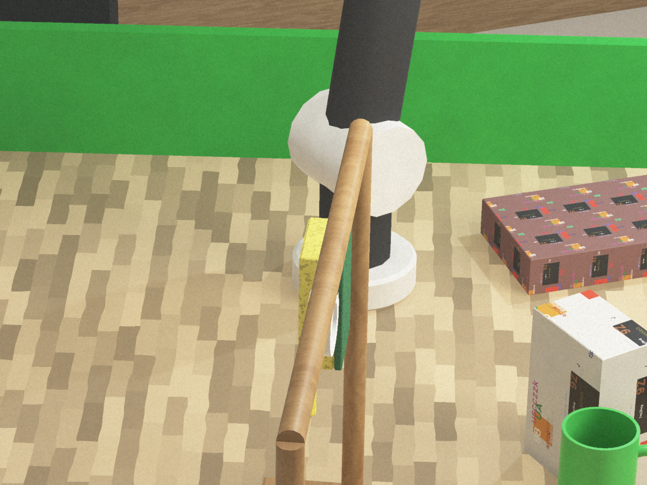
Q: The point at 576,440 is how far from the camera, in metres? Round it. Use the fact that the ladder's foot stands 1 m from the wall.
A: Seen from the camera, the point at 576,440 lies at a depth of 2.2 m.
